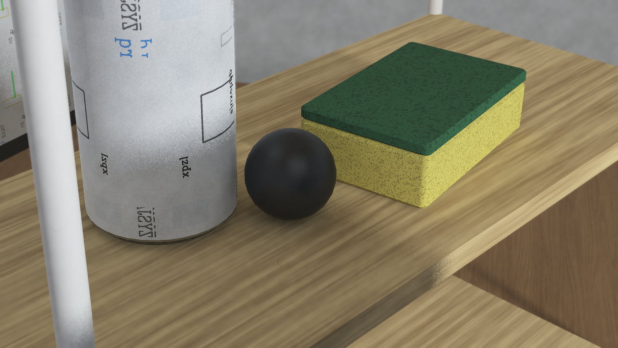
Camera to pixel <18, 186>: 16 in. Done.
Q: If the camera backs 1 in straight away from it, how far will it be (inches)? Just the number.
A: 17
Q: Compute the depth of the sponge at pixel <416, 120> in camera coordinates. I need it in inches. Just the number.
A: 15.7
